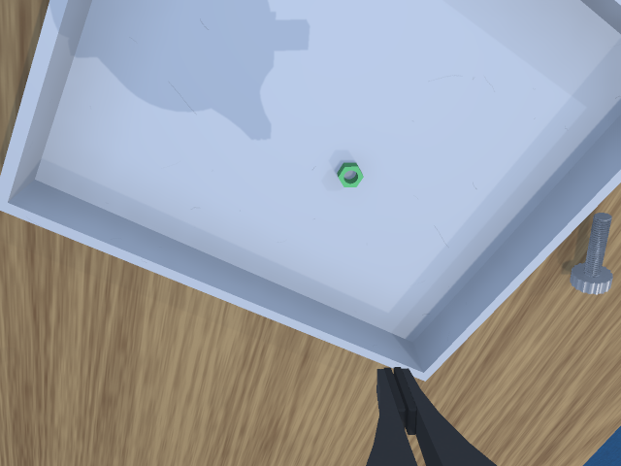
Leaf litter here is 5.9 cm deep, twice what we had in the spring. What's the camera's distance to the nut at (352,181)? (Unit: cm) 26.3 cm
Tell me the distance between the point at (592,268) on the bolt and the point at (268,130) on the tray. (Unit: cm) 22.9 cm
